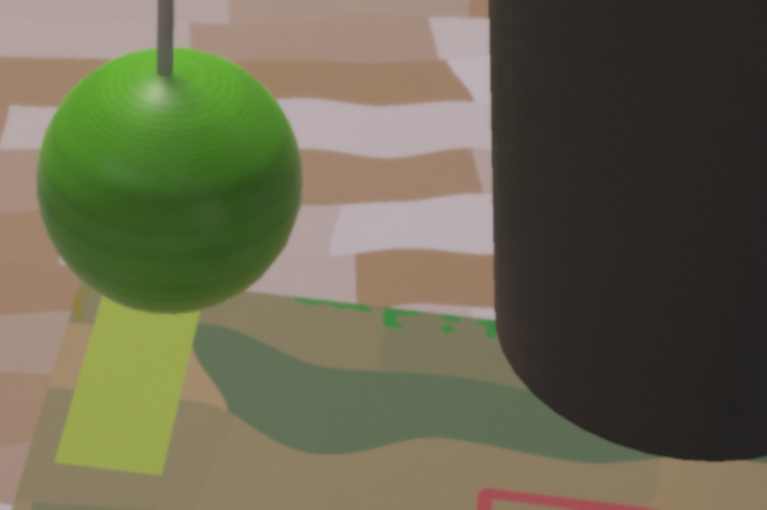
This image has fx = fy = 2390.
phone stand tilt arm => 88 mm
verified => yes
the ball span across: 39 mm
